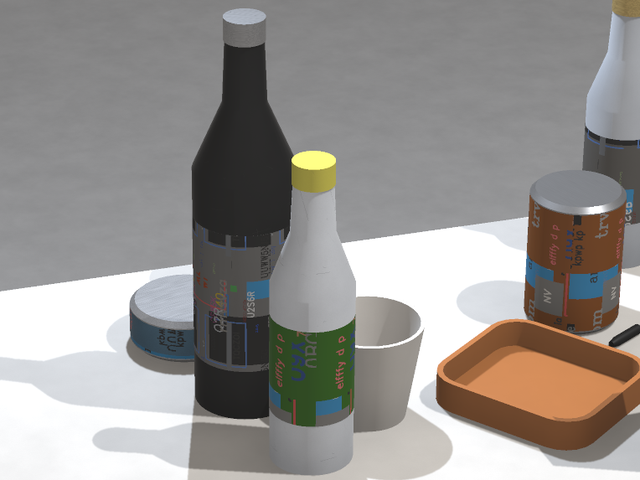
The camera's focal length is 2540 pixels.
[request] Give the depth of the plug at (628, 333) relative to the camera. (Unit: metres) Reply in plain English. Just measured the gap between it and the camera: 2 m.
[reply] Relative to the camera, the plug at (628, 333) sits at a depth of 2 meters.
